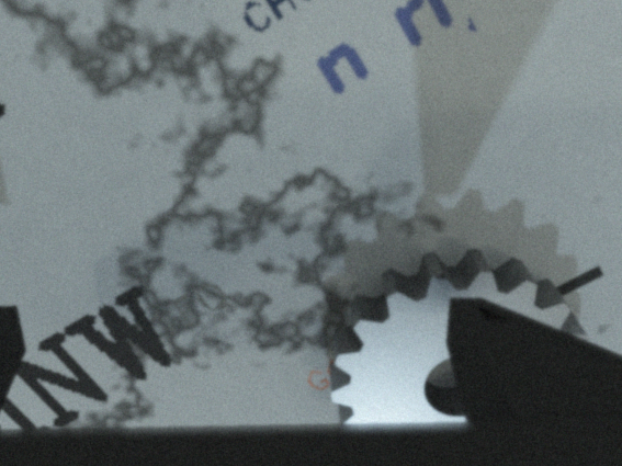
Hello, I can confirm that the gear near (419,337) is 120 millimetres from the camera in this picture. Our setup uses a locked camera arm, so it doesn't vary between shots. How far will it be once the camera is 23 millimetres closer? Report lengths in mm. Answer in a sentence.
It works out to 97 millimetres.
